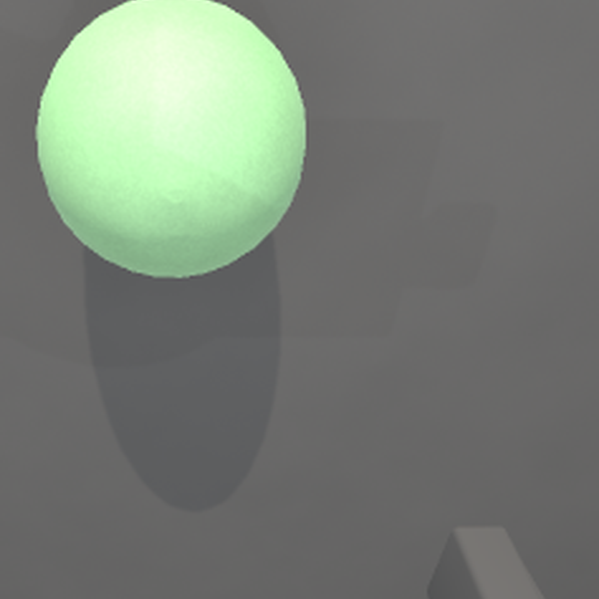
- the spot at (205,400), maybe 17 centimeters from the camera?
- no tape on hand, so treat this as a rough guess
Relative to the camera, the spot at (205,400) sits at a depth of 21.6 centimeters.
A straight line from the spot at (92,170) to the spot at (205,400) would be 11.4 centimeters long.
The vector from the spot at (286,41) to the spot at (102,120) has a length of 6.5 centimeters.
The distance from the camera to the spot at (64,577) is 25 centimeters.
